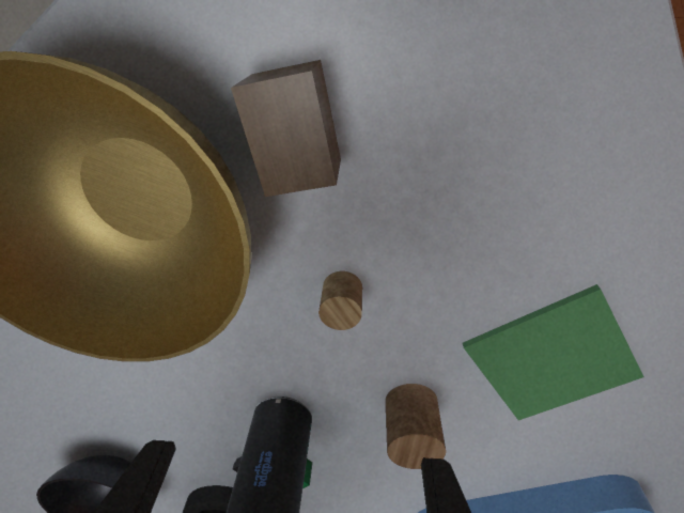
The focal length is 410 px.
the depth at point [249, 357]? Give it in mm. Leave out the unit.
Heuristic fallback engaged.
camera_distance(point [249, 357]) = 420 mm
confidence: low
344
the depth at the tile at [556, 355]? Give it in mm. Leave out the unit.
315
